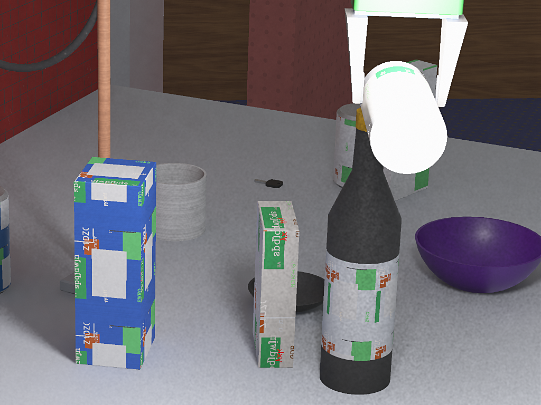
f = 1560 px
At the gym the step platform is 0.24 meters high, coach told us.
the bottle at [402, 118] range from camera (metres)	1.27
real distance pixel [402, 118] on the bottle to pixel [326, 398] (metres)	0.45
